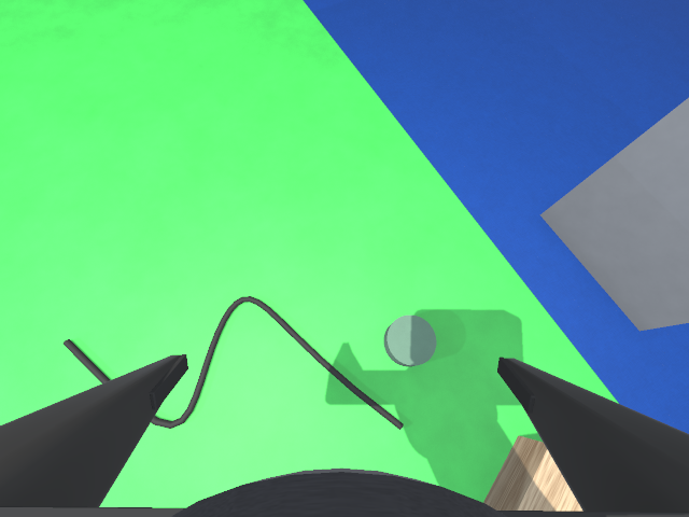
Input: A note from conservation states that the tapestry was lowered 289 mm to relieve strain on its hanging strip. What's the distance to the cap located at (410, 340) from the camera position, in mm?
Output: 318
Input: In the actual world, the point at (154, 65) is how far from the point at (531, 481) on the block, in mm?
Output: 627
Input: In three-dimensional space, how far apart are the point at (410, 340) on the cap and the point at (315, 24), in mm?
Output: 478
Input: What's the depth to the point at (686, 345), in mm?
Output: 1043
